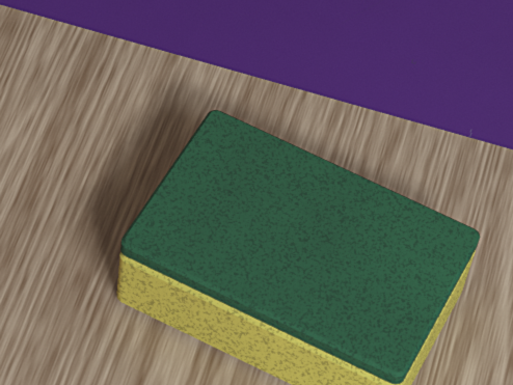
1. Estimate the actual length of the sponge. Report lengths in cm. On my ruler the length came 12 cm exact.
12
